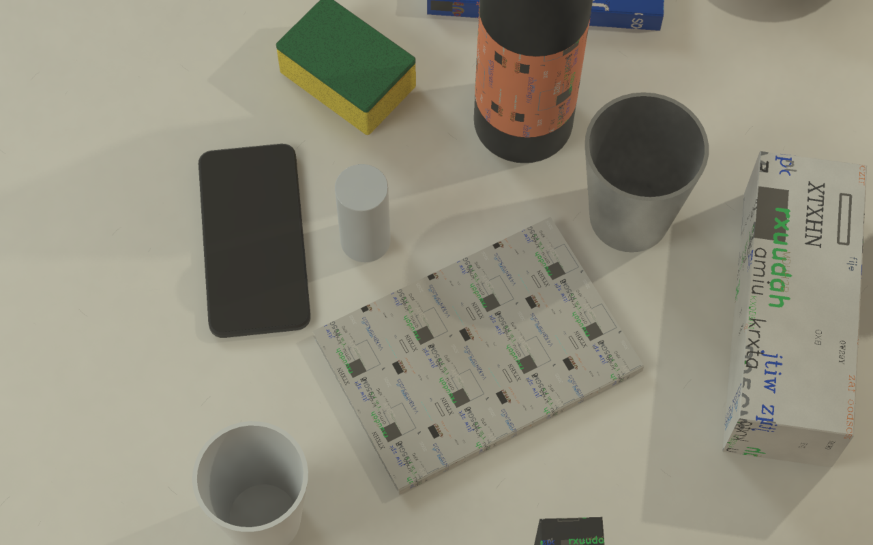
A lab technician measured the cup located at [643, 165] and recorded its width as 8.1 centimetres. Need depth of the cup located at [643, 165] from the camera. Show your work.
True size = 8.1 cm (your figure)
Endpoints: (585, 138), (686, 199)
Size in the image = sqrt((686 - 585)^2 + (199 - 138)^2) = 118 px
Focal length: about 1670 px
Depth = focal length * true size / size in the image = 1670 * 8.1 / 118 = 114.6 cm
